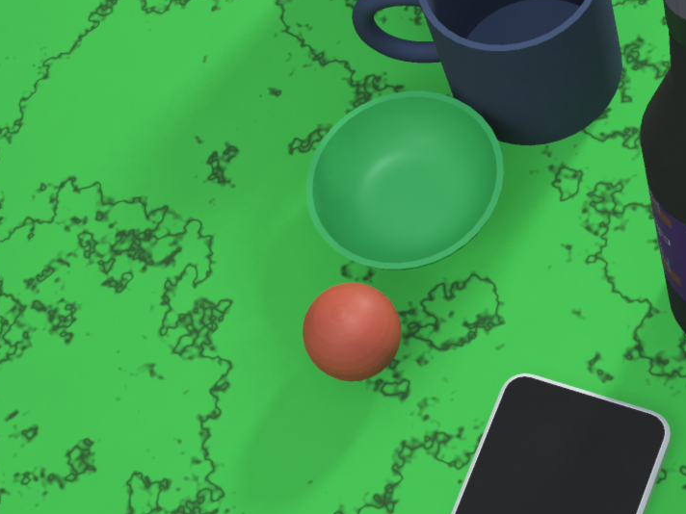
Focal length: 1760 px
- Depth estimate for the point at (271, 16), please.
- 87 cm
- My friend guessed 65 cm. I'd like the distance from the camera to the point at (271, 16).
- 87 cm
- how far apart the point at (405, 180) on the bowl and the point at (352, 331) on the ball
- 9.8 cm
